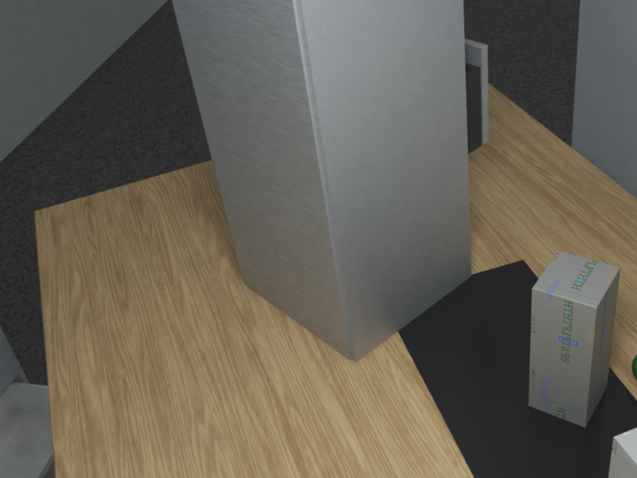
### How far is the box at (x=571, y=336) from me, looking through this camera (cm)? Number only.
85.1

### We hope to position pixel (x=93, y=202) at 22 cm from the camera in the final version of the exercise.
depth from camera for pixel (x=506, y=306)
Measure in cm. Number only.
109.9

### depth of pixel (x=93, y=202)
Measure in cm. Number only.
147.4

